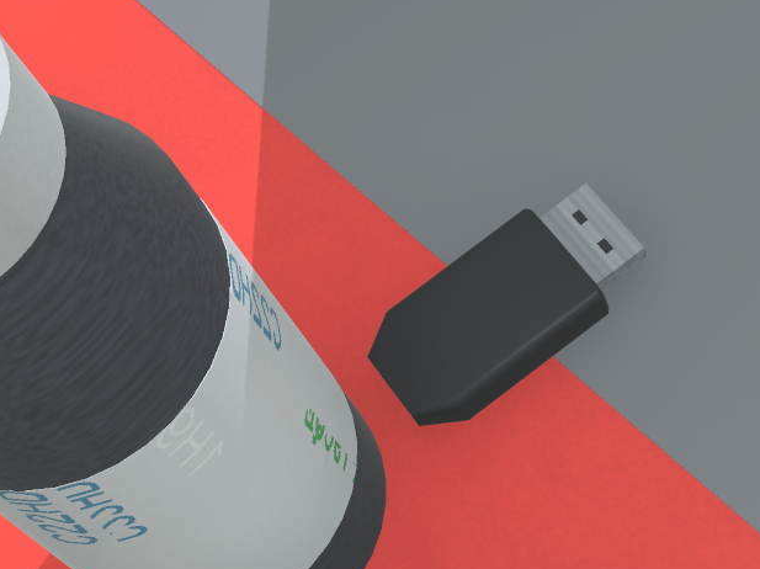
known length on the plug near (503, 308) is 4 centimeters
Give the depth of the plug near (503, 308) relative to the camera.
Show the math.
Real span = 4.0 cm (your figure)
Opposite edges: (393, 392), (619, 220)
Apparent span = √((619 − 393)² + (392 − 220)²) = 284 px
Focal length ≈ 1980 px
Distance from the camera = focal length × real span ÷ apparent span = 1980 × 4.0 ÷ 284 = 27.9 cm
